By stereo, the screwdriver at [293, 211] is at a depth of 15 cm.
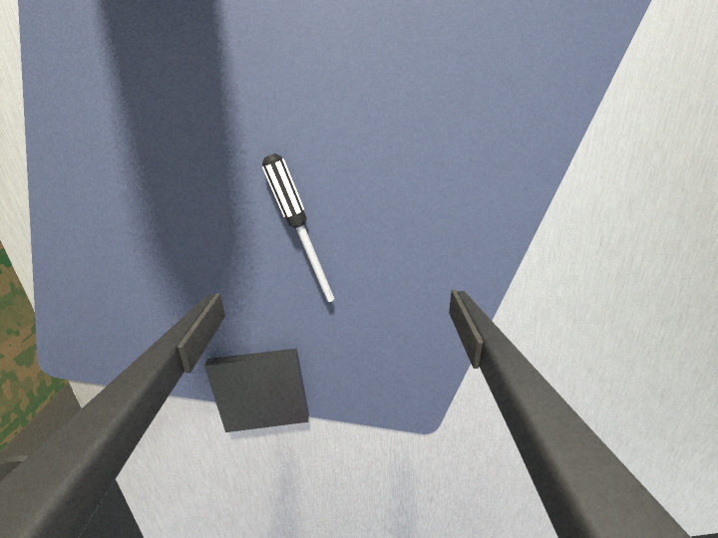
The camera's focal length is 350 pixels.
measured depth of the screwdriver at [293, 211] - 15 cm
